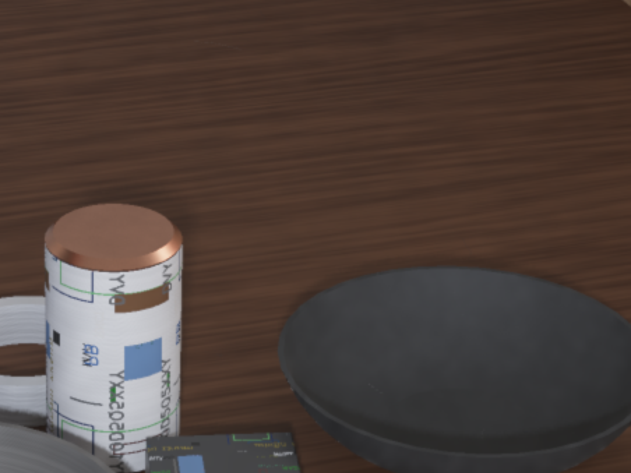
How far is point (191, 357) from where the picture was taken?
Roughly 129.2 cm.
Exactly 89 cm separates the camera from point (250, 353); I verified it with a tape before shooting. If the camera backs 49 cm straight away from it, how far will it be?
138 cm.
